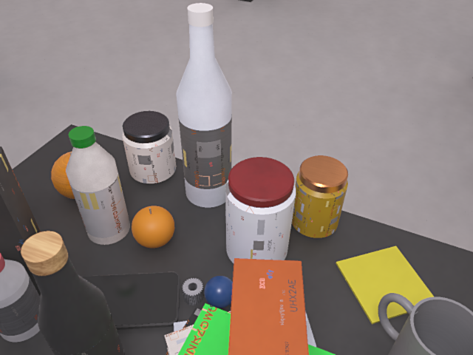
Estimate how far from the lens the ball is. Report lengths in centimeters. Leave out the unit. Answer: 52
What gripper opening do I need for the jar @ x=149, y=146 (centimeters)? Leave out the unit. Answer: 7.6
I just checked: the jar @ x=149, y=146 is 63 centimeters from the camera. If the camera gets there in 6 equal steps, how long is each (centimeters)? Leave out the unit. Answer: 10.5
